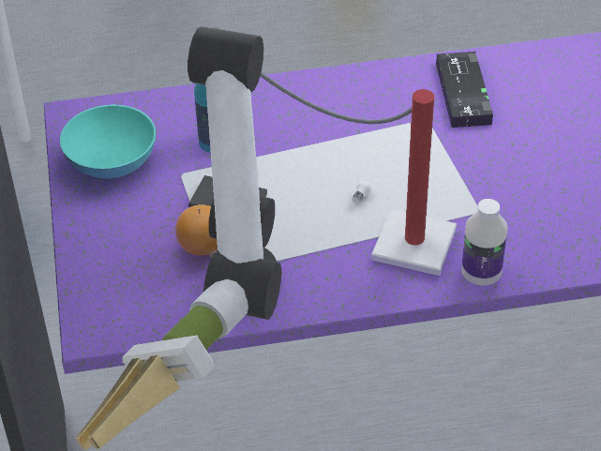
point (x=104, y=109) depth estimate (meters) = 2.2
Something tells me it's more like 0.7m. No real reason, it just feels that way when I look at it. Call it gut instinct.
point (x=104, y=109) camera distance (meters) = 2.2
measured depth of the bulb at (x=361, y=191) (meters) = 2.1
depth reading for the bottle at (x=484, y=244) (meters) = 1.9
